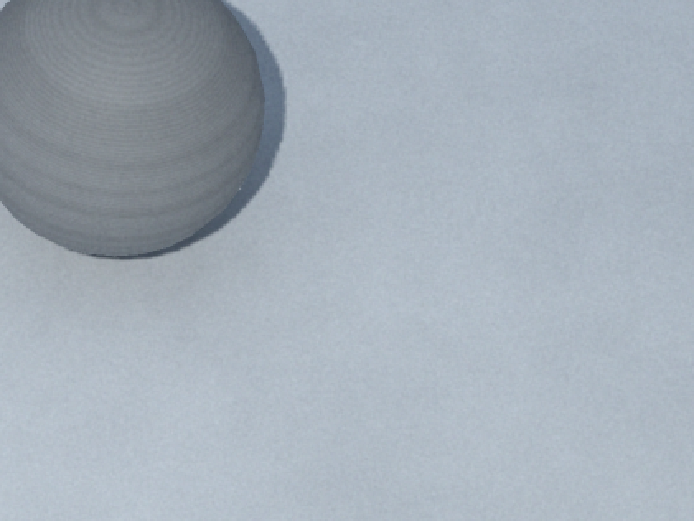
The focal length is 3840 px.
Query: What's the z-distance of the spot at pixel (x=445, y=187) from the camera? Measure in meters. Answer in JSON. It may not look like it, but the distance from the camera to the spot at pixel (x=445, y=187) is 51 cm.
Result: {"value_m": 0.51}
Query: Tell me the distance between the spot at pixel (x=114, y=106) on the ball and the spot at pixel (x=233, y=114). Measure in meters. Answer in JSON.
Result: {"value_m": 0.016}
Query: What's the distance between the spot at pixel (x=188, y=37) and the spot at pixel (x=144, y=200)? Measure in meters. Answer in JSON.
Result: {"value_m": 0.021}
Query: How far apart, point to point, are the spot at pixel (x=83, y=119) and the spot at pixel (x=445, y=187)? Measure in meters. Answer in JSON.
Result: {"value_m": 0.062}
